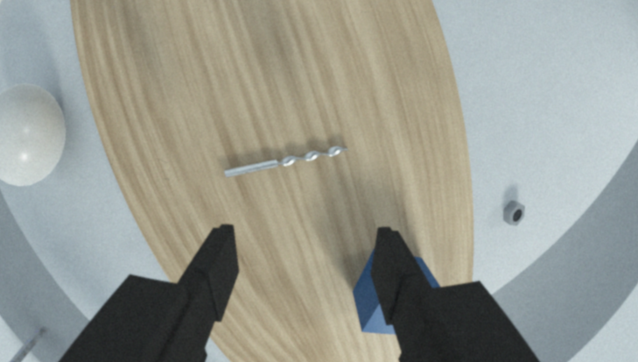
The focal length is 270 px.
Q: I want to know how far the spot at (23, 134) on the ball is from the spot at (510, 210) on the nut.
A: Approx. 0.31m
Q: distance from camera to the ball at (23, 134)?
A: Approx. 0.078m
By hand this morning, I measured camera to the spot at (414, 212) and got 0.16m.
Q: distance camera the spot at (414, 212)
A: 0.16m
